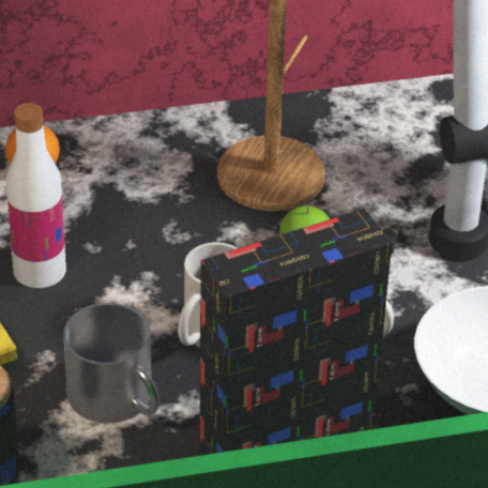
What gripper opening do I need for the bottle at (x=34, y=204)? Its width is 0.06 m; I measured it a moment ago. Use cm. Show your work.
Actual size = 6.0 cm (your figure)
Answer: 6.0 cm
